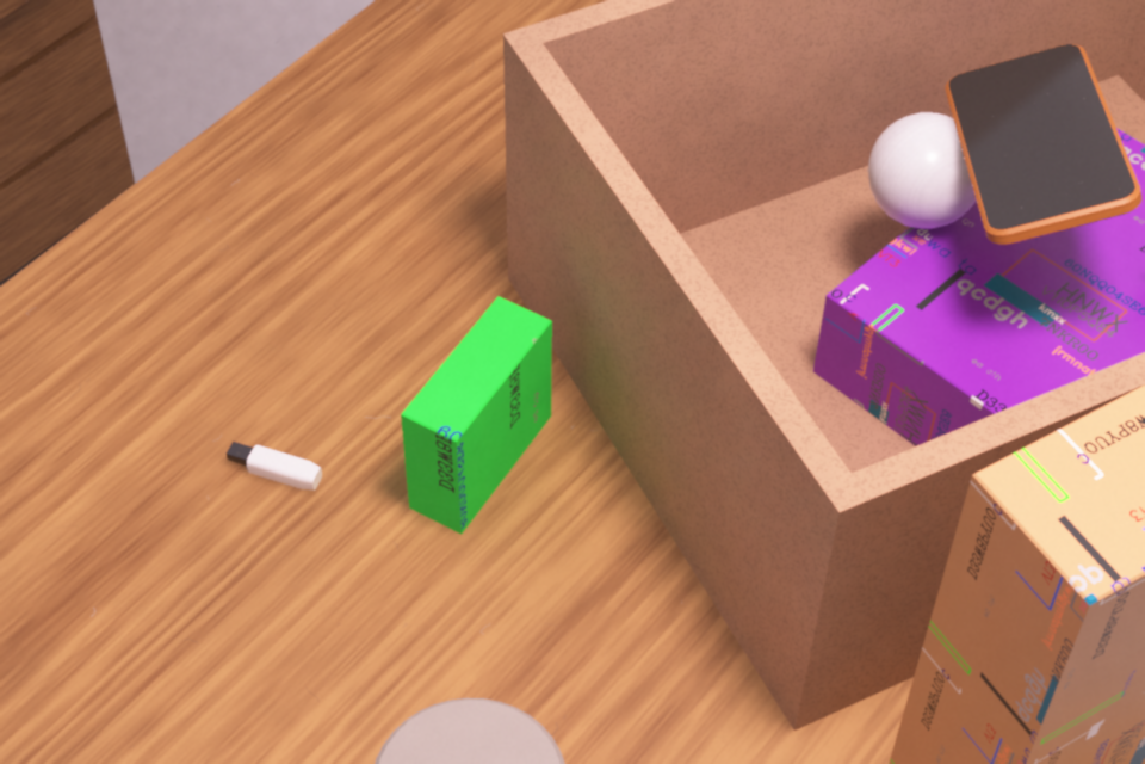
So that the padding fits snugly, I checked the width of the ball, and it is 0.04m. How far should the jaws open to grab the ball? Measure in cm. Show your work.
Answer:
Actual size: about 4.0 cm (given)
So the width is 4.0 cm.
